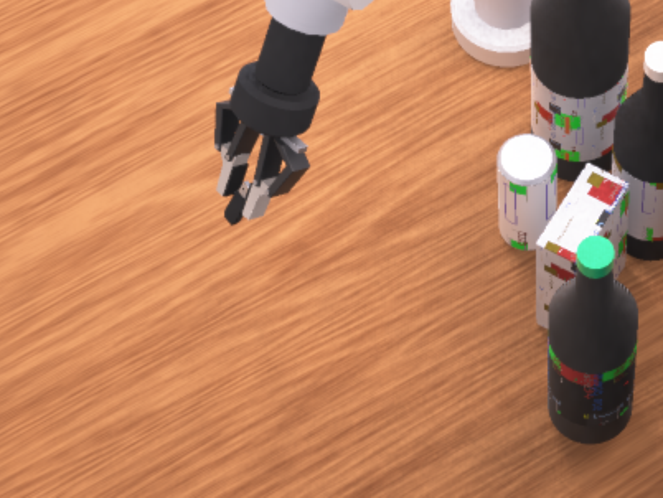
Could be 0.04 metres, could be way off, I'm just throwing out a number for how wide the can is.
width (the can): 0.05 metres.
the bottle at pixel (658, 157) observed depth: 2.31 metres.
